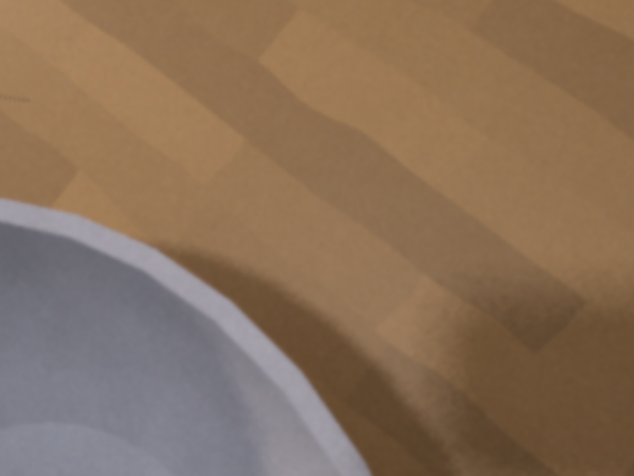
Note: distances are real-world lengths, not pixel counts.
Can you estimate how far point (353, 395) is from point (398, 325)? 1.3 cm
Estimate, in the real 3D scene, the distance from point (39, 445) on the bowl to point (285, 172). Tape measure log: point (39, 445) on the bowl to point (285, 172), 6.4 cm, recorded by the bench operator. 6.4 cm
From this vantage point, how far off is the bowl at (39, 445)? 12.9 cm
